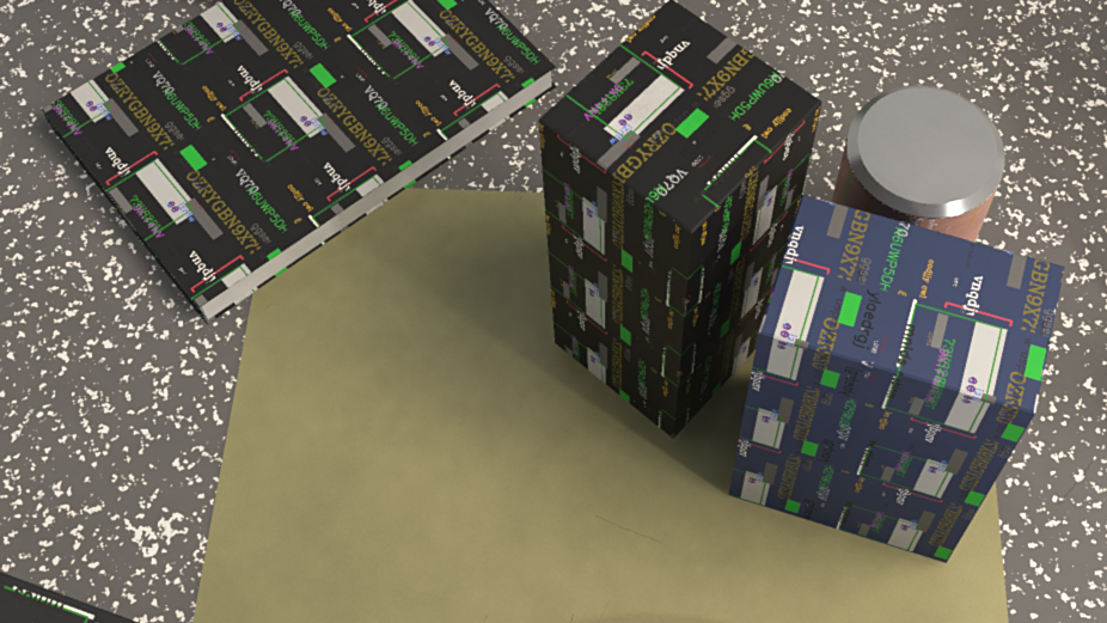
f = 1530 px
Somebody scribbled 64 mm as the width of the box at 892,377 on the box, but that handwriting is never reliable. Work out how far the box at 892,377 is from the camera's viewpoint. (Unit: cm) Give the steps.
True size ≈ 9.8 cm
Edge pixels: (757, 346), (1029, 421)
Size in pixels = √((1029 − 757)² + (421 − 346)²) = 282 px
Depth = focal length × true size / size in pixels = 1530 × 9.8 / 282 = 53.2 cm
